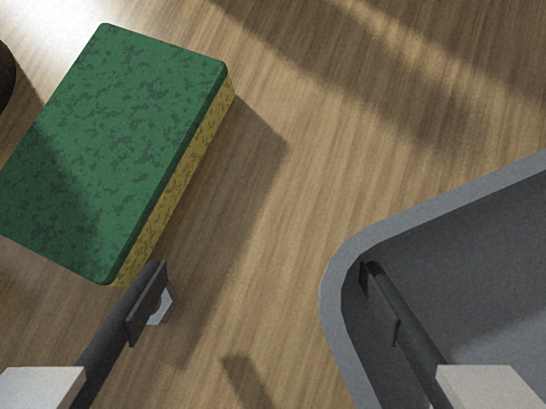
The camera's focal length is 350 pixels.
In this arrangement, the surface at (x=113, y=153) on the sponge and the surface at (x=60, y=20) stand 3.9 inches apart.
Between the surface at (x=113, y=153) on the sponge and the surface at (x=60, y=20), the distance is 3.9 inches.
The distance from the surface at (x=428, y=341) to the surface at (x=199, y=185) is 3.9 inches.
